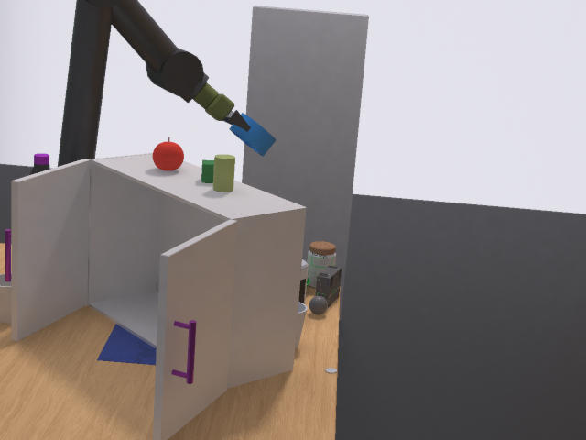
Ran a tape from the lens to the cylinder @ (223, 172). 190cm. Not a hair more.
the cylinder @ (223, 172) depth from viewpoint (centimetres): 190
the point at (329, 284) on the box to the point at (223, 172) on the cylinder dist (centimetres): 46
